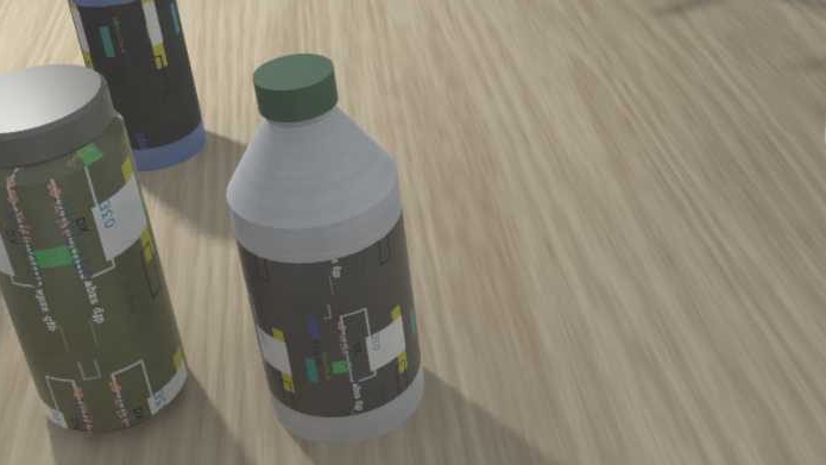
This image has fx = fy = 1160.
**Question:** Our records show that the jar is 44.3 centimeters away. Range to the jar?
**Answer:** 44.3 centimeters.

